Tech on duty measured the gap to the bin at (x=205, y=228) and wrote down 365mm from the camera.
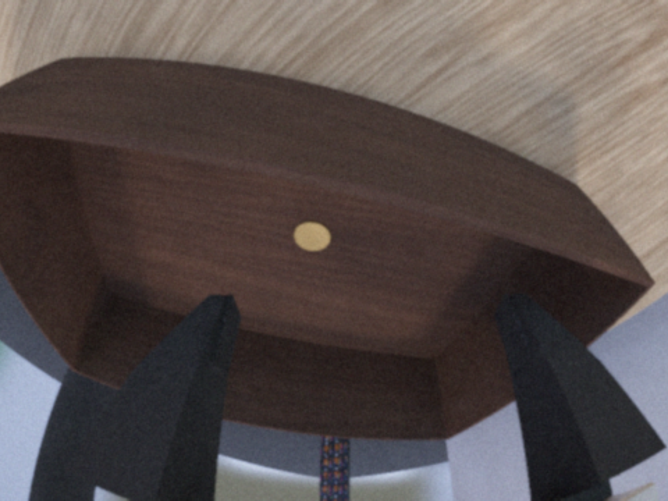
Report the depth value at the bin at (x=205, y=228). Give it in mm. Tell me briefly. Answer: From what you told me, 365mm.
